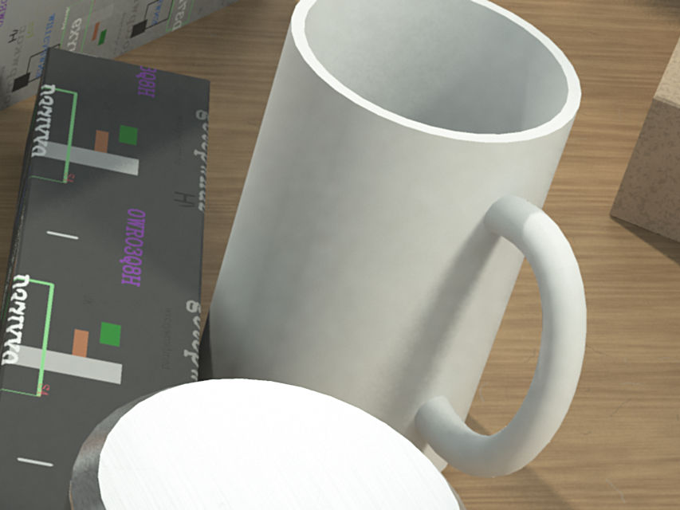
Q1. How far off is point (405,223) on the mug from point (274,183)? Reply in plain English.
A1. The direct distance between point (405,223) on the mug and point (274,183) works out to 1.4 inches.

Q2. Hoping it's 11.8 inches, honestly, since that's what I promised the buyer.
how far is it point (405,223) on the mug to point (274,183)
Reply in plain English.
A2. As the crow flies, point (405,223) on the mug to point (274,183) is 1.4 inches.

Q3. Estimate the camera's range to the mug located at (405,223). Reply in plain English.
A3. The mug located at (405,223) sits 23.3 inches from the camera.

